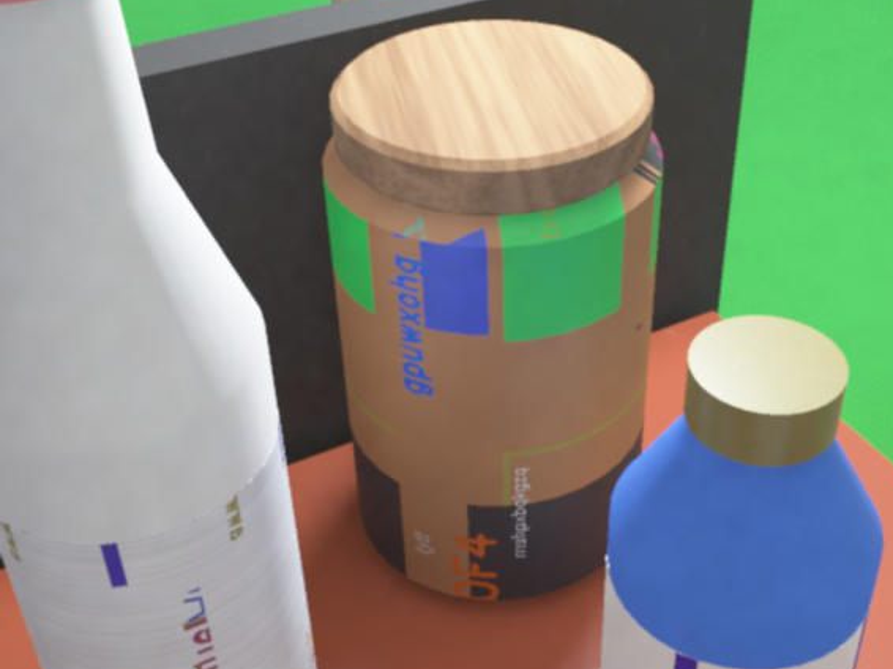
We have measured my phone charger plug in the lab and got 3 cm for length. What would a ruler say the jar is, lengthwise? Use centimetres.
Approx. 16 cm.
